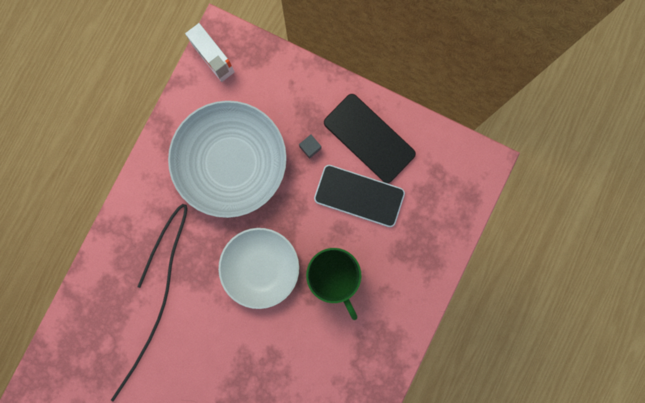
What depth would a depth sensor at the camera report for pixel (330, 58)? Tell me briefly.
Somewhere near 186.8 centimeters.
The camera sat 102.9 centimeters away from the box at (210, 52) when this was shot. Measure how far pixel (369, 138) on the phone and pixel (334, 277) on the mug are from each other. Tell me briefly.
24 centimeters
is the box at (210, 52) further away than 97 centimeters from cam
yes
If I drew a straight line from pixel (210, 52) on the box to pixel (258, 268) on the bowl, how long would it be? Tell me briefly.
Straight line: 36 centimeters.
